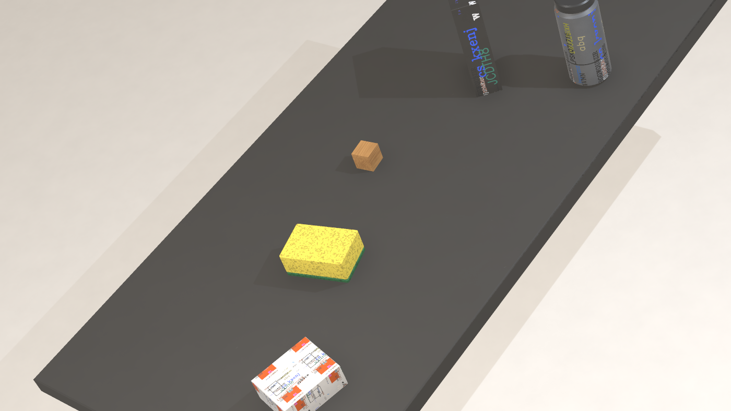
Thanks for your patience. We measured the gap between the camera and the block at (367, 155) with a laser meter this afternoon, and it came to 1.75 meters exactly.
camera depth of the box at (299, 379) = 1.52 meters
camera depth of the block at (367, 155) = 1.75 meters
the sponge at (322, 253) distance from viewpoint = 1.64 meters
